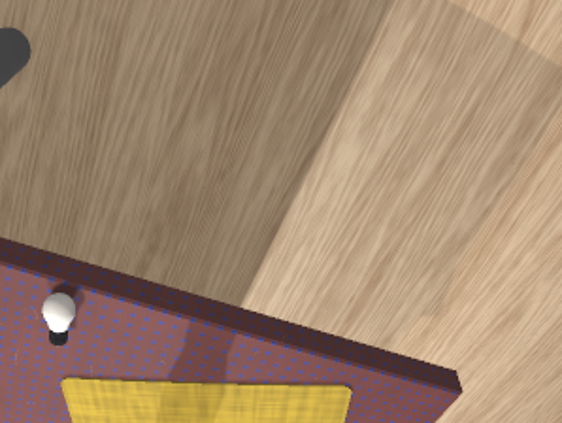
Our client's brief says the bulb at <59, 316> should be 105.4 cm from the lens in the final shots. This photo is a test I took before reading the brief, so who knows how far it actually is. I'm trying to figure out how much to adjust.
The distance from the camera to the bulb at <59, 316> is 34.4 cm.
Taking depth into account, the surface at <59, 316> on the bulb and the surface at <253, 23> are 73.7 cm apart.
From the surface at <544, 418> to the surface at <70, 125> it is 157.3 cm.
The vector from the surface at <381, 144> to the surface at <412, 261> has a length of 29.8 cm.
